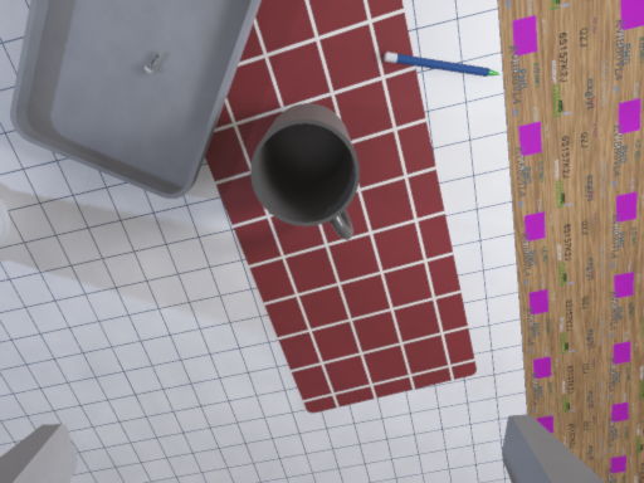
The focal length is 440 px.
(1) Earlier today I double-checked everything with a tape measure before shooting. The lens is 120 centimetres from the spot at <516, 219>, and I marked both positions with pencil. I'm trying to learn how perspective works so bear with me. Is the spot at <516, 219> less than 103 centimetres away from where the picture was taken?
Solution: Nope
